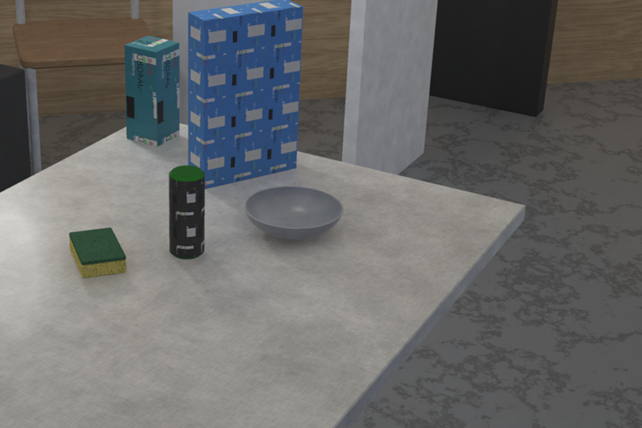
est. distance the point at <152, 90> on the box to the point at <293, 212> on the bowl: 39 centimeters.
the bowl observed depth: 190 centimeters.
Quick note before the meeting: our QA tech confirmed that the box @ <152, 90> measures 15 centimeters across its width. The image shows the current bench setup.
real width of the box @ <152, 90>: 15 centimeters.
